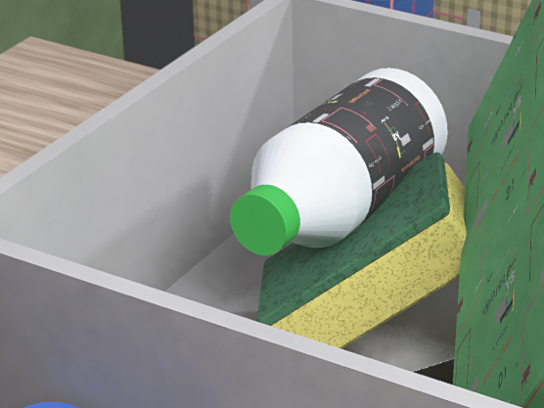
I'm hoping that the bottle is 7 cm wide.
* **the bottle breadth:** 6 cm
